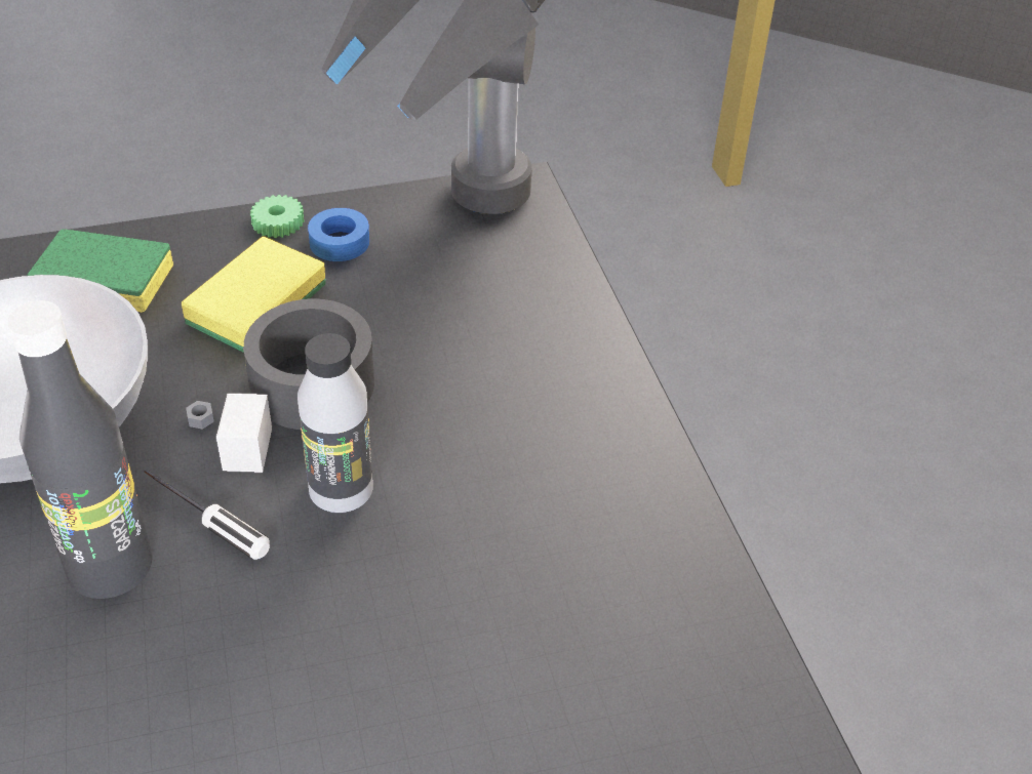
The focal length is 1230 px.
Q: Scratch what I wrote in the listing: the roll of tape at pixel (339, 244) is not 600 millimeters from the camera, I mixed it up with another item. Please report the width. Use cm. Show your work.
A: Depth ≈ 110.8 cm
Opposite edges: (309, 234), (368, 234)
Apparent span = 368 − 309 = 59 px
True span = depth × apparent span / focal length = 110.8 × 59 / 1230 = 5.3 cm
